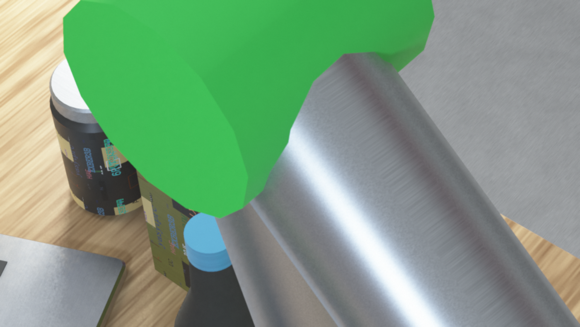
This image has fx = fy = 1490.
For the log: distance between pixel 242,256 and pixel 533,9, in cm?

182.4 cm.

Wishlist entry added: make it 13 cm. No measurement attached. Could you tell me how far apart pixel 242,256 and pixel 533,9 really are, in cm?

182.4 cm.

